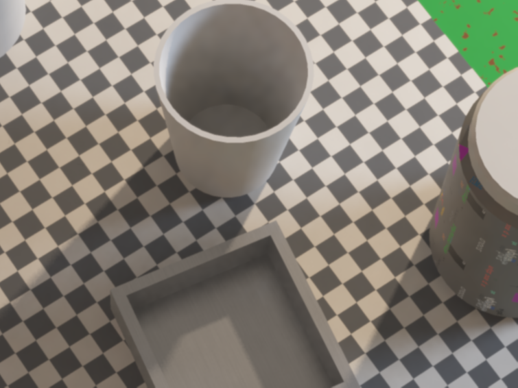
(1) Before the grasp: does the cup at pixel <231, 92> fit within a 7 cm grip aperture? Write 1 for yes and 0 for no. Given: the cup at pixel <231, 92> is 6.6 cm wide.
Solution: 1
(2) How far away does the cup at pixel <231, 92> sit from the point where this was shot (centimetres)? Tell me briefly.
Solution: It's 99 cm away.
